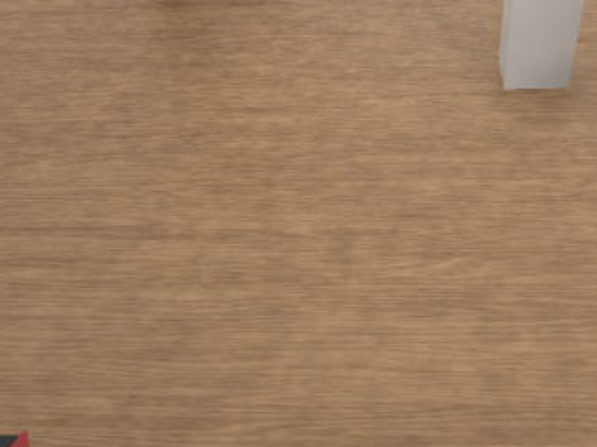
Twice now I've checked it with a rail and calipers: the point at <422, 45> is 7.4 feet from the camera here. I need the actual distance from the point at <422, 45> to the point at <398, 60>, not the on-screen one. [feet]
approx. 0.4 feet

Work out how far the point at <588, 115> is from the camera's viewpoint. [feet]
approx. 6.3 feet

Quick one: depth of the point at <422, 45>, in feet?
7.4 feet

